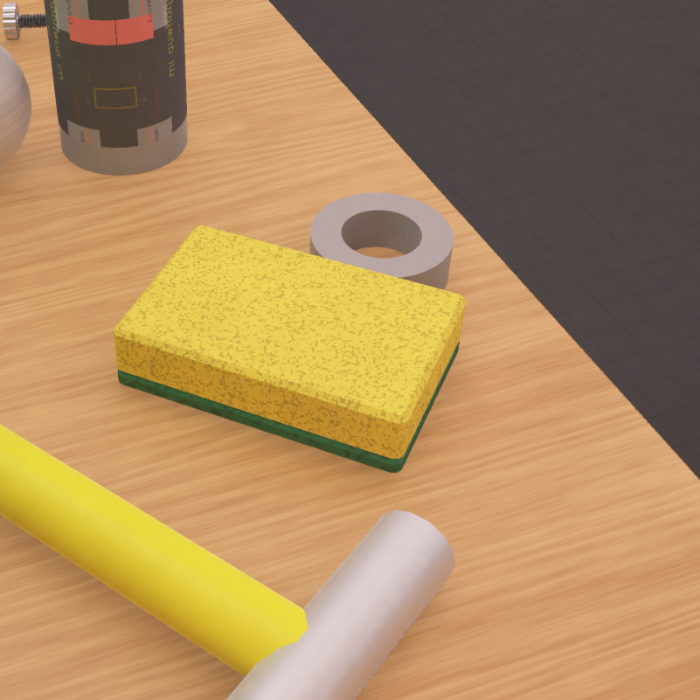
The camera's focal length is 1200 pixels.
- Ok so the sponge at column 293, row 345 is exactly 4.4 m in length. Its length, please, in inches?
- It looks closer to 4.4 inches, so I'd double-check that 4.4 m.
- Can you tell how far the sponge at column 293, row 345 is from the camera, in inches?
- 16.5 inches
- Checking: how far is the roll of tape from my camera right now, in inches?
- 19.6 inches
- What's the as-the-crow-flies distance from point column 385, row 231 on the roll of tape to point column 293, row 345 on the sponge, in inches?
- 4 inches
